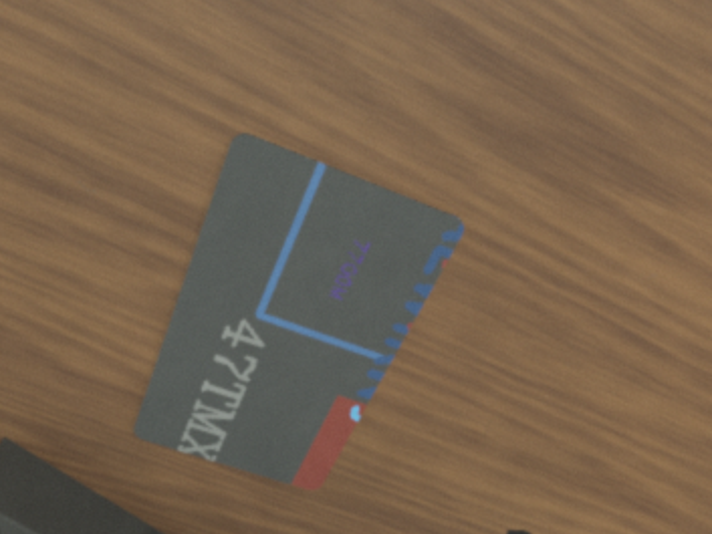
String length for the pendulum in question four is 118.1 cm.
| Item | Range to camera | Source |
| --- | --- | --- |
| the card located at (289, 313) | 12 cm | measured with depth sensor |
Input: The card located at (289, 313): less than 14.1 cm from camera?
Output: yes
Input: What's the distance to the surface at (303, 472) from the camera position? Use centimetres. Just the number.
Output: 13.6
